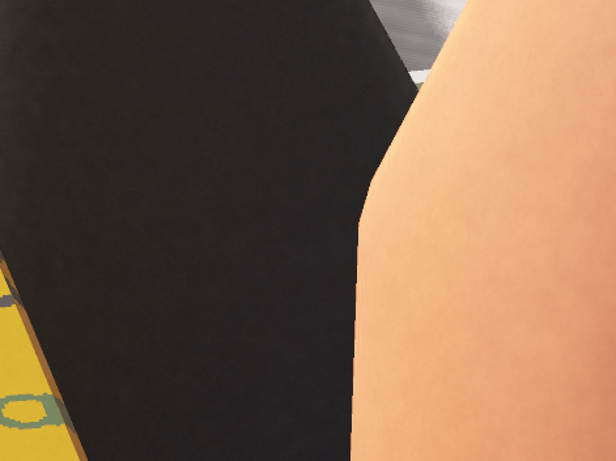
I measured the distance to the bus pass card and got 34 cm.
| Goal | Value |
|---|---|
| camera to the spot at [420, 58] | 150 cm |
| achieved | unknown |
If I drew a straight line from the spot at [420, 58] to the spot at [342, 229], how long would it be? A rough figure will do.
around 25 cm
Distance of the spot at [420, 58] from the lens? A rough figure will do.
around 76 cm
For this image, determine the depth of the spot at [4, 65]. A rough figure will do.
around 50 cm
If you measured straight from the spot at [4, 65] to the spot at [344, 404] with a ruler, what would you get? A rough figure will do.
around 4 cm
